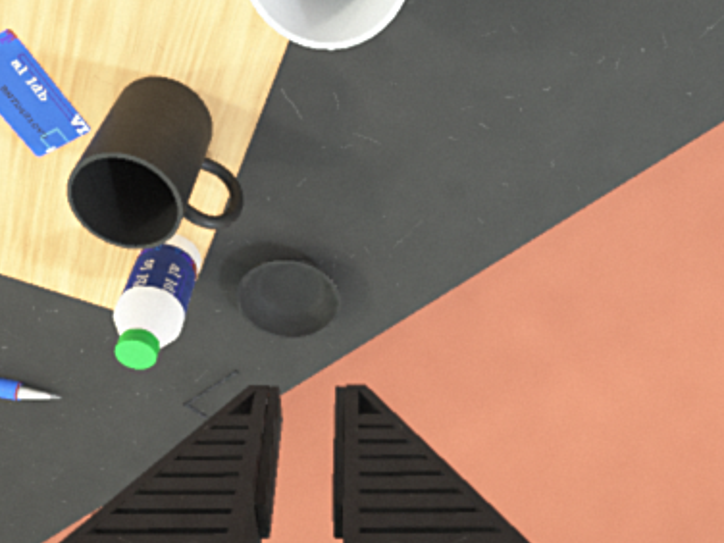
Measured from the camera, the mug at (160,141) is 0.44 meters away.
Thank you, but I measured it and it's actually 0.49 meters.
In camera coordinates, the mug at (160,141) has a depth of 0.49 meters.
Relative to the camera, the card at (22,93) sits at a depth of 0.56 meters.
